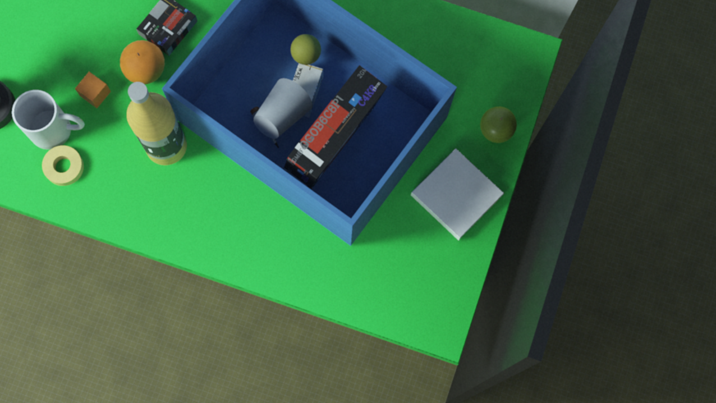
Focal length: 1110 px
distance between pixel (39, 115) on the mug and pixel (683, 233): 5ft
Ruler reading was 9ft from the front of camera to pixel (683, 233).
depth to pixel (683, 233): 9ft
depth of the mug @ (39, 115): 7ft
